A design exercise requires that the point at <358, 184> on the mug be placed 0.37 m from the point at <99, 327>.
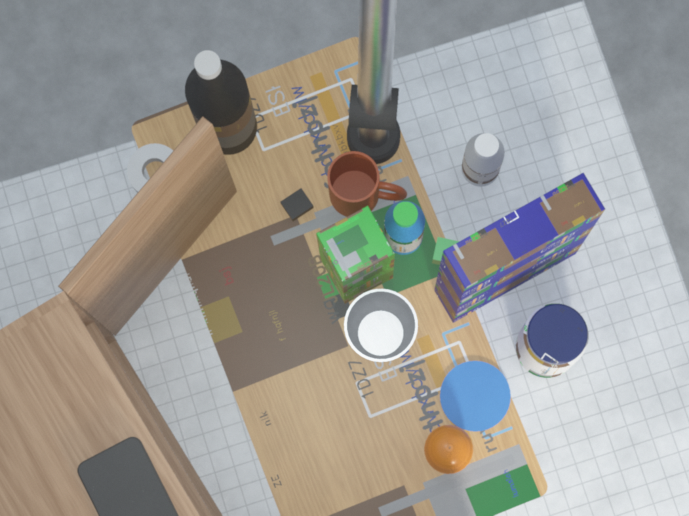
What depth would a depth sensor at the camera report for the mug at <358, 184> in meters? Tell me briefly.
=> Maybe 2.3 m.
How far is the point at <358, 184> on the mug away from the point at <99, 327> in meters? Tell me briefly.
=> Close to 0.4 m.
